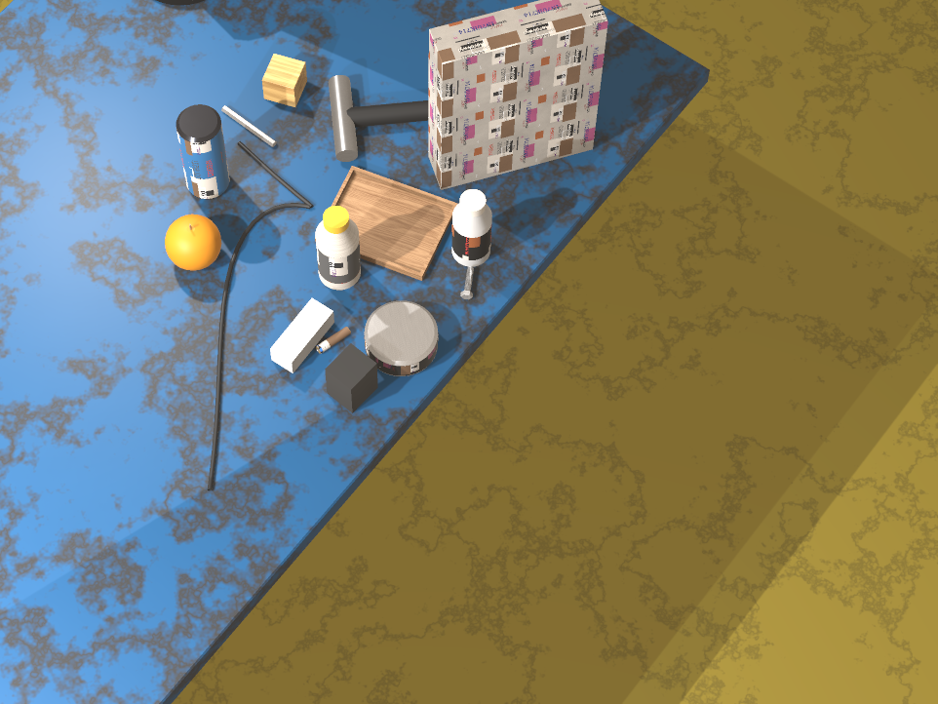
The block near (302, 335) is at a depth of 2.6 metres.
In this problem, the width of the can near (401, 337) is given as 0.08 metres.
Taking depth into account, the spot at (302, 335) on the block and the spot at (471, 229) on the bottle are 0.22 metres apart.
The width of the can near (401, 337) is 0.08 metres.
